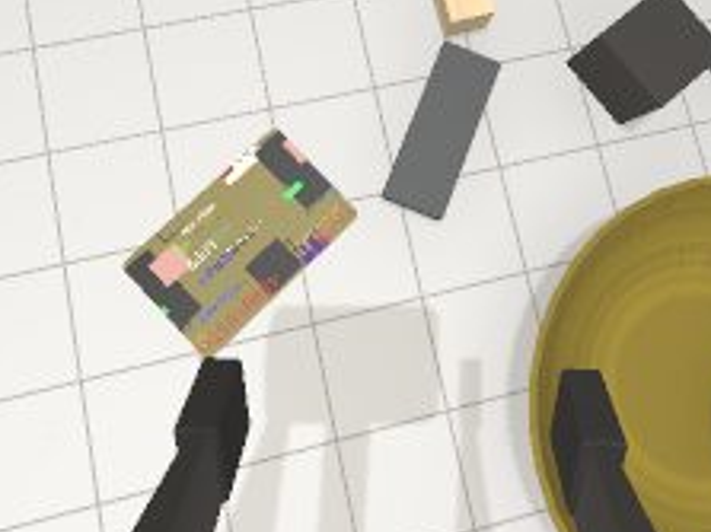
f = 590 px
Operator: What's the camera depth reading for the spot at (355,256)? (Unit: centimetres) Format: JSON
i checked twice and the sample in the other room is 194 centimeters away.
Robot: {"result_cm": 25.9}
